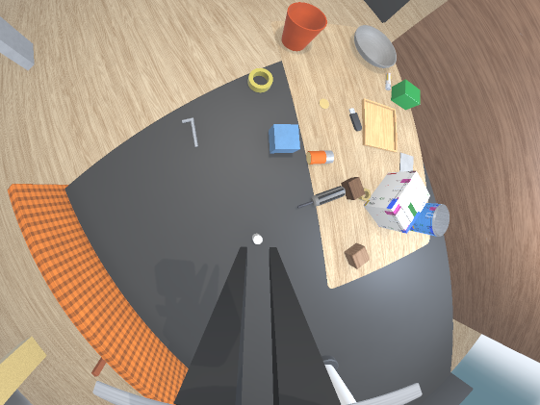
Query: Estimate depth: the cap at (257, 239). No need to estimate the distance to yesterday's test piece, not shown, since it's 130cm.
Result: About 40.8cm from the camera.
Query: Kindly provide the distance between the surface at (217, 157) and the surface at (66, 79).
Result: That's roughly 166.2cm.
